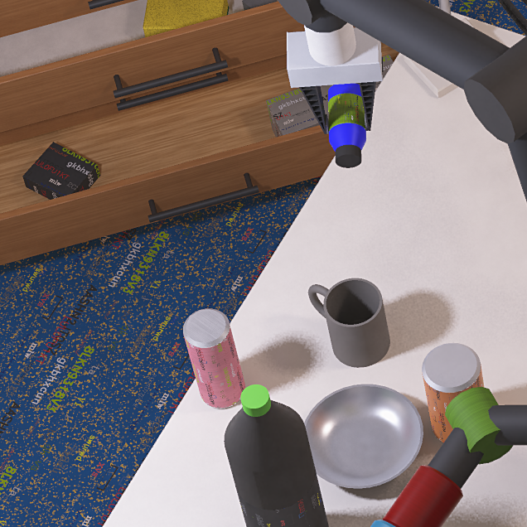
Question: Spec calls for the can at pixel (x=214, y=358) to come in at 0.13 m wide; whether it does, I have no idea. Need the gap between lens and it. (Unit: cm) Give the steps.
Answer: True size ≈ 5.1 cm
Edges: (192, 364), (236, 352)
Size in pixels = sqrt((236 - 192)^2 + (364 - 352)^2) = 46 px
Focal length ≈ 3420 px
Depth = focal length * true size / size in pixels = 3420 * 5.1 / 46 = 379.2 cm
